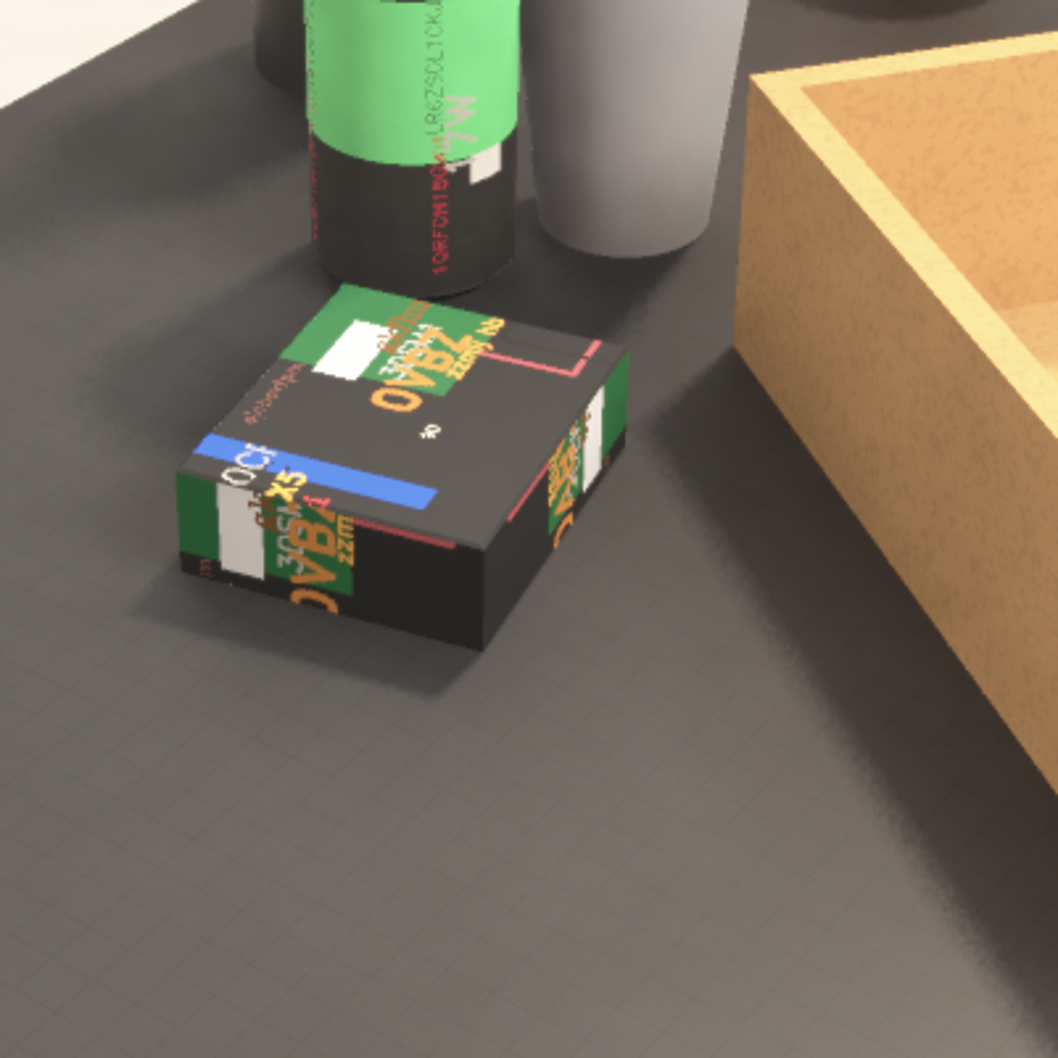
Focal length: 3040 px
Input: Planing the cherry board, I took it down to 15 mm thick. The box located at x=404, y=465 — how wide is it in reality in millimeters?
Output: 83 mm.
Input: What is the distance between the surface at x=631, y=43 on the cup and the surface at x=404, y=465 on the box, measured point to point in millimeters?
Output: 147 mm.
